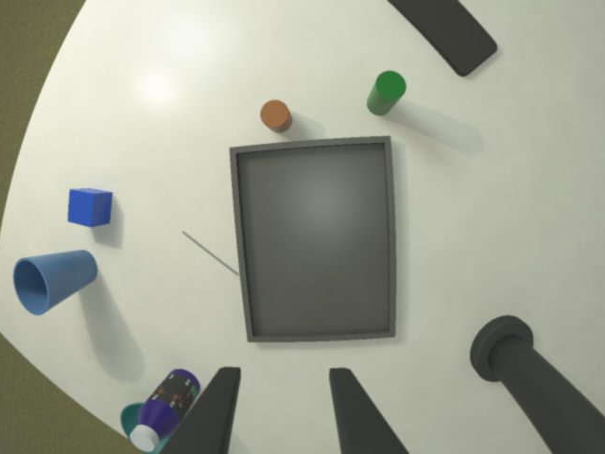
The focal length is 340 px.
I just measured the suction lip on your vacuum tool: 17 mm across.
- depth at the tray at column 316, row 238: 369 mm
